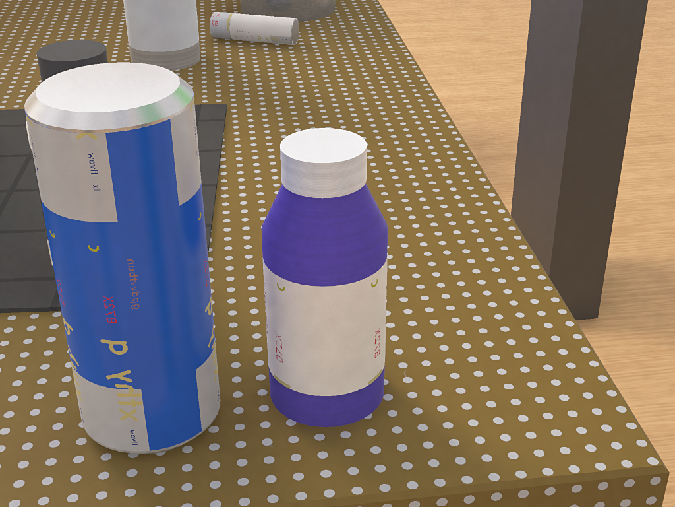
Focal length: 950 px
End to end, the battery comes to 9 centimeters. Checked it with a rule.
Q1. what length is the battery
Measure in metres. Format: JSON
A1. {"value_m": 0.09}

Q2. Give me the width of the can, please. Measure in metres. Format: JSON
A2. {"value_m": 0.063}

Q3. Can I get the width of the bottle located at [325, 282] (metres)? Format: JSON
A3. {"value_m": 0.055}

